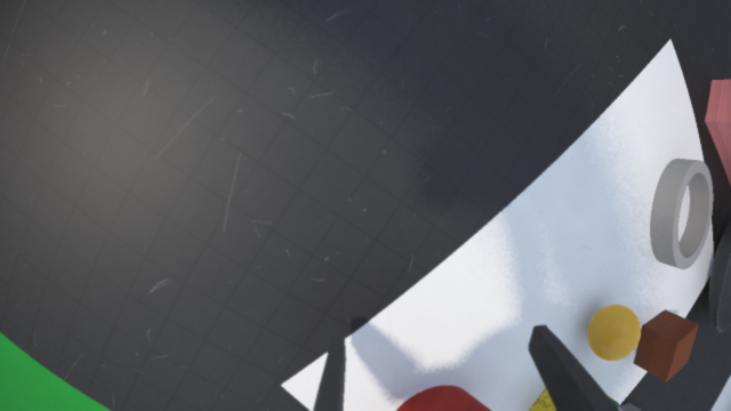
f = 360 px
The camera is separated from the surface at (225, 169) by 151 mm.
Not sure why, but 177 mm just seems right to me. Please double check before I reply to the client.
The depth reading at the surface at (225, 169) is 151 mm.
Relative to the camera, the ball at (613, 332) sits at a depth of 197 mm.
